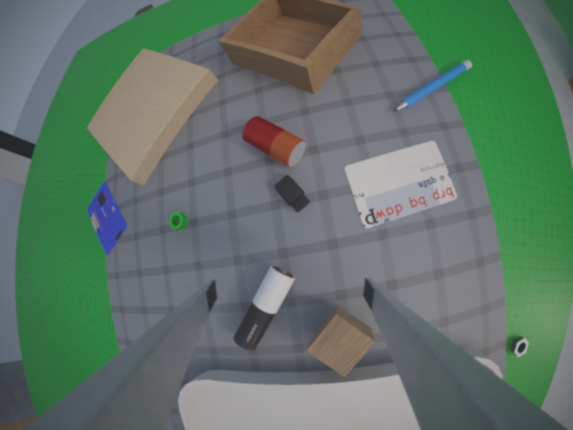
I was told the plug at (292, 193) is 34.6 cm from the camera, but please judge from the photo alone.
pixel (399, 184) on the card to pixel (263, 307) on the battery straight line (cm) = 14.4
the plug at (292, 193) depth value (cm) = 20.1
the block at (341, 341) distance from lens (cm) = 15.2
